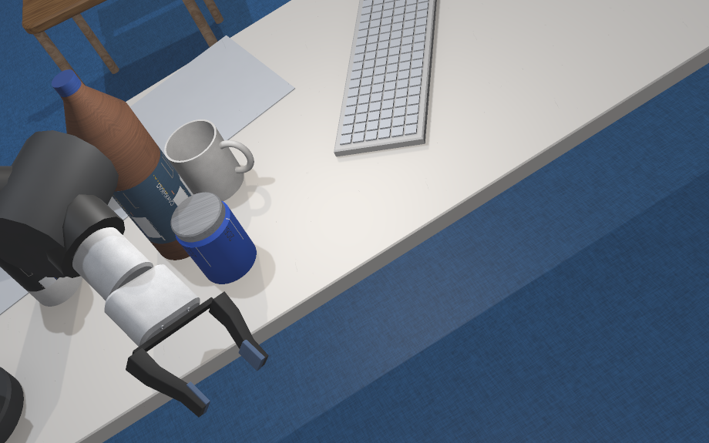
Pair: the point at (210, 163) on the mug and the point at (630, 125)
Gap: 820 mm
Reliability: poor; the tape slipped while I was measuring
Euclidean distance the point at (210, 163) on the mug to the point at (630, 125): 1069 mm.
